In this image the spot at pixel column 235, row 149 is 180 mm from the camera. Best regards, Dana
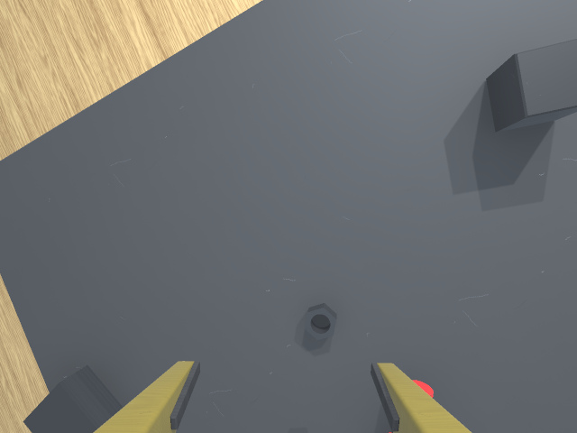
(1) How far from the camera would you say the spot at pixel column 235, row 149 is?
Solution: 180 mm.
